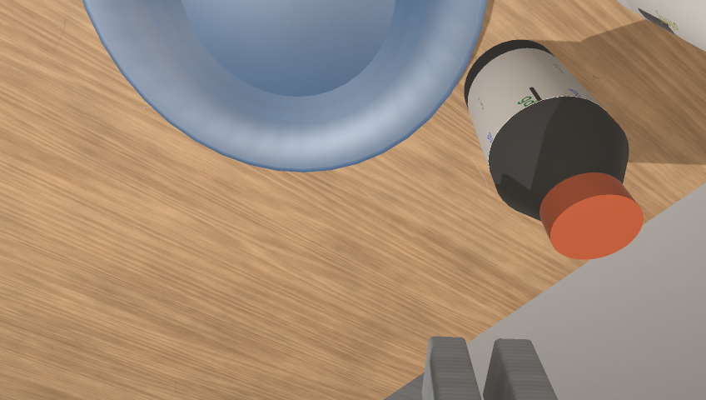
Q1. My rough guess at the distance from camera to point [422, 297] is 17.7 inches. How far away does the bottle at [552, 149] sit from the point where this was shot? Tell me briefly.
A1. Maybe 6.2 inches.

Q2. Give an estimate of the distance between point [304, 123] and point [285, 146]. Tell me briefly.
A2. Approximately 0.7 inches.

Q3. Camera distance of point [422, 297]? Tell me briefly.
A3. Close to 14.4 inches.

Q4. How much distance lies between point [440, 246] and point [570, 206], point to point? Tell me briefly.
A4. approx 7.5 inches

